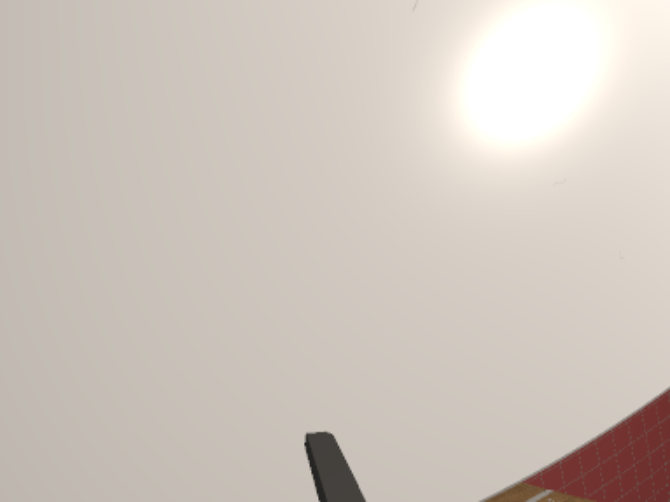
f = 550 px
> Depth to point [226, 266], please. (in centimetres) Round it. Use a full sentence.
The distance between the lens and point [226, 266] is 18 centimetres.
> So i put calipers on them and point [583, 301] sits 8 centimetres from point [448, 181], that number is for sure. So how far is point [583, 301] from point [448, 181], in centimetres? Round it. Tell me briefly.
Straight-line distance, point [583, 301] to point [448, 181]: 8 centimetres.
